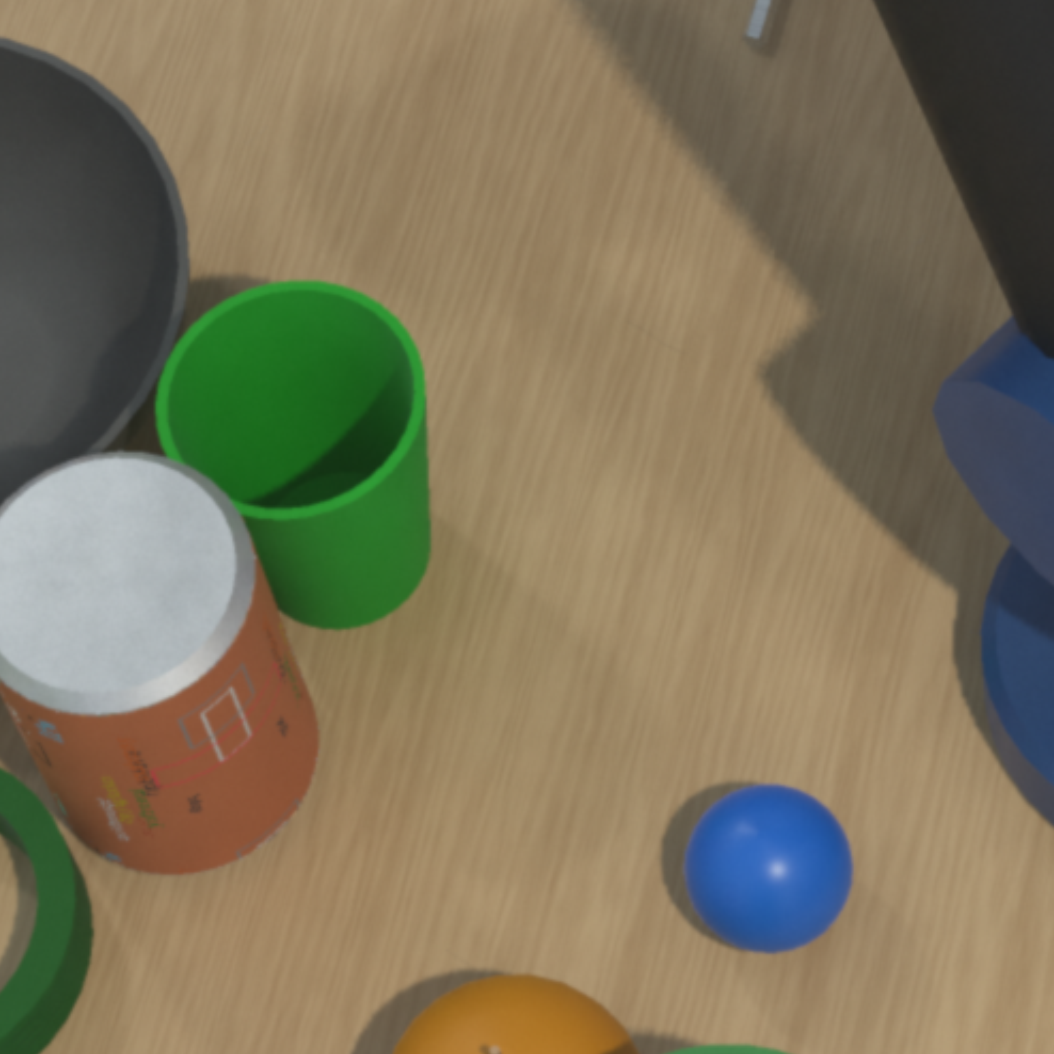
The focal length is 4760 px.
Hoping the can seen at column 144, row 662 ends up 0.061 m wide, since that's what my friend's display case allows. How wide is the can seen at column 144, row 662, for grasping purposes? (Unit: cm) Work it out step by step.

Depth ≈ 119.9 cm
Endpoints: (13, 717), (277, 611)
Size in the image = √((277 − 13)² + (717 − 611)²) = 284 px
Real size = depth × size in the image ÷ focal length = 119.9 × 284 ÷ 4760 = 7.2 cm
